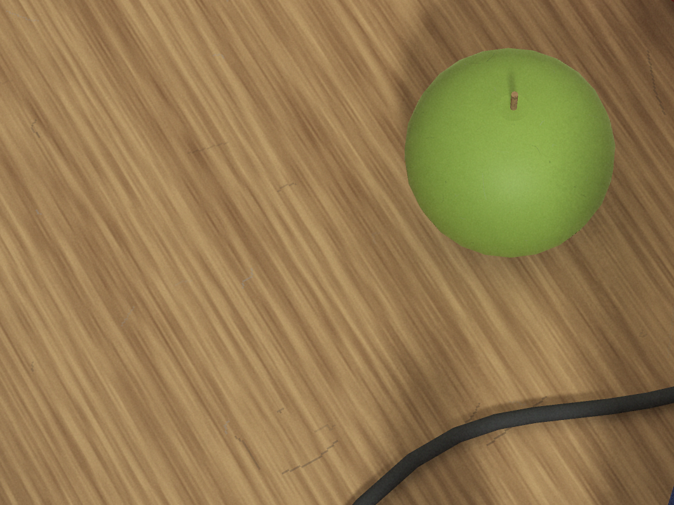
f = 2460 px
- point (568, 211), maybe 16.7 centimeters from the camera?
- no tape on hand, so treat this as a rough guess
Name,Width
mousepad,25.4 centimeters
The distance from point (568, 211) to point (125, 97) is 19.6 centimeters.
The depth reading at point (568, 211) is 91.6 centimeters.
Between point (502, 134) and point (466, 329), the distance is 8.8 centimeters.
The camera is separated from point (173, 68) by 100.2 centimeters.
